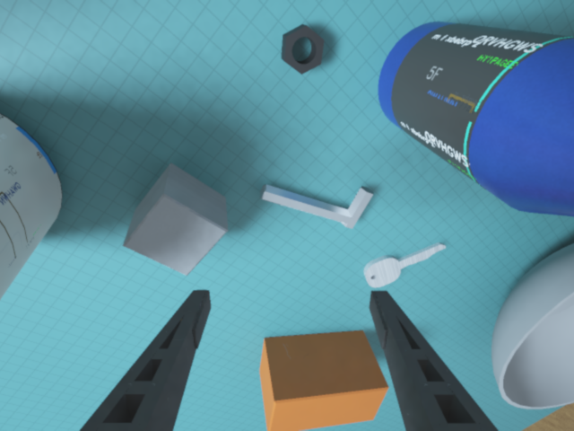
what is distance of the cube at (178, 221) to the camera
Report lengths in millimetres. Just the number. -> 146
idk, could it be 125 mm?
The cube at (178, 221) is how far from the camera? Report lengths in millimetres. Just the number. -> 146
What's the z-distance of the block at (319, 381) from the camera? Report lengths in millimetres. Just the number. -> 222
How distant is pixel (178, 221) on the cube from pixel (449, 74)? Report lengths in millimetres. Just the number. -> 118
